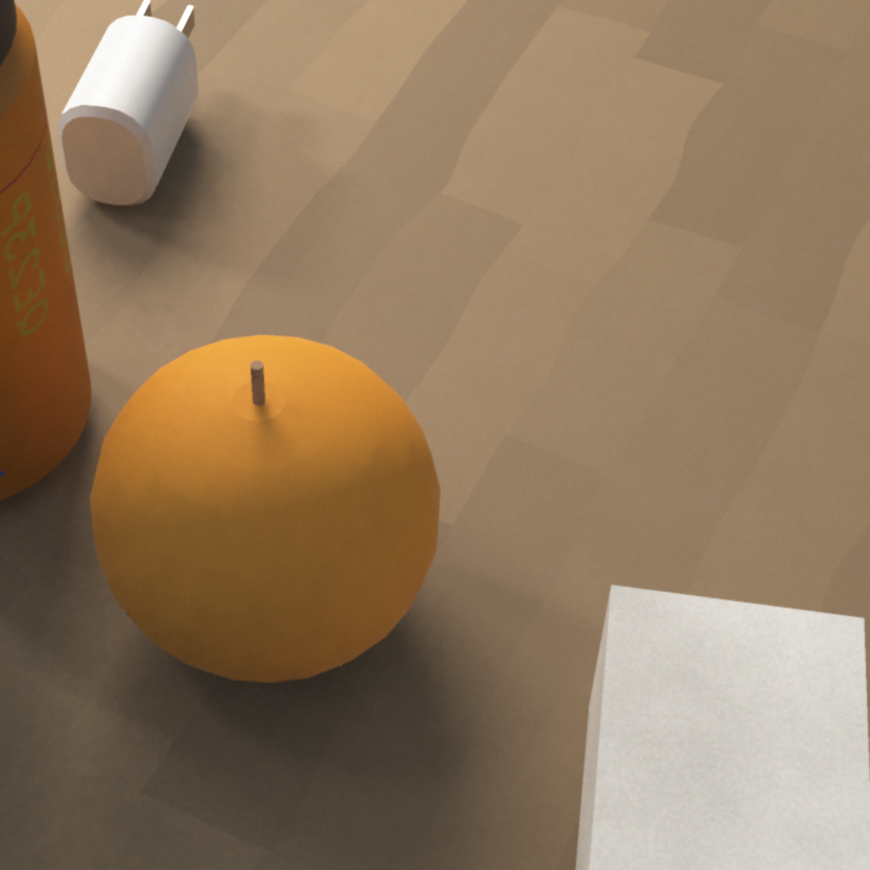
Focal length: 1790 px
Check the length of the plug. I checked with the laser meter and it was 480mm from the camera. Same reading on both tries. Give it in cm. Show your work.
Distance ≈ 48.0 cm, as given
Opposite edges: (87, 195), (168, 23)
Apparent size = √((168 - 87)² + (195 - 23)²) = 190 px
Physical size = distance · apparent size / focal length = 48.0 · 190 / 1790 = 5.1 cm
